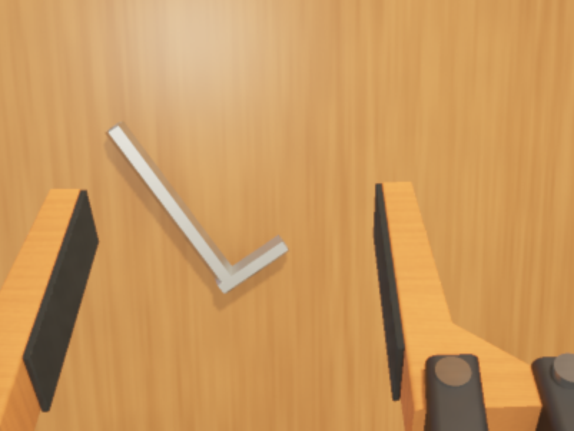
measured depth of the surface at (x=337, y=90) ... 28.5 cm.
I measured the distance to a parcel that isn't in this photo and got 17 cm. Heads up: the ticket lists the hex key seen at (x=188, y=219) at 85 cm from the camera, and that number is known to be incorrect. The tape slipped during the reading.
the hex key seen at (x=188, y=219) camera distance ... 28.5 cm.
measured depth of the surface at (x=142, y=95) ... 27.7 cm.
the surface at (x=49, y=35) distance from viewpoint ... 26.8 cm.
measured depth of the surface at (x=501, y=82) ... 29.2 cm.
